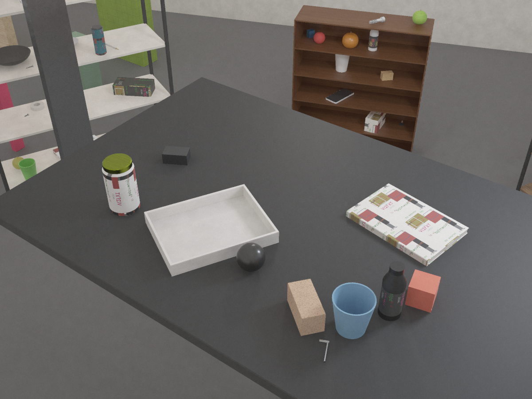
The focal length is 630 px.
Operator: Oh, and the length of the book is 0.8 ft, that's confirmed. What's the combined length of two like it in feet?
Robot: 1.6 ft
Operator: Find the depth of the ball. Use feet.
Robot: 4.5 ft
